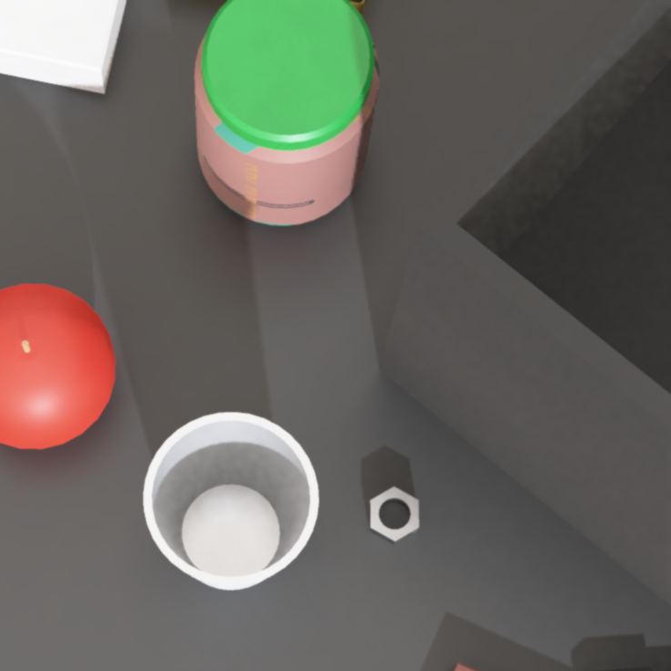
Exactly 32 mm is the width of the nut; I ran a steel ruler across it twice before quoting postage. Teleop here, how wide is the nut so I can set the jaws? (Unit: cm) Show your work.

Real size ≈ 3.2 cm, as given
So the width is 3.2 cm.
